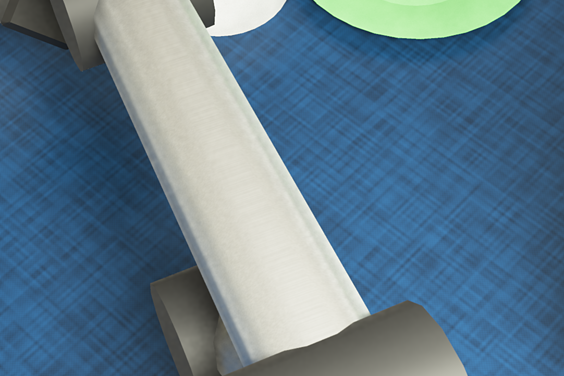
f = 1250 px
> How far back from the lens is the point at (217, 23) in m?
0.989 m
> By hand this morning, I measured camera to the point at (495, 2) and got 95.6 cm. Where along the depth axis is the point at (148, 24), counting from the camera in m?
0.644 m
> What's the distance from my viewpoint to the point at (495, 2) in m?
0.956 m
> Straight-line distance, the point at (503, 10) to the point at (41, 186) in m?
0.37 m
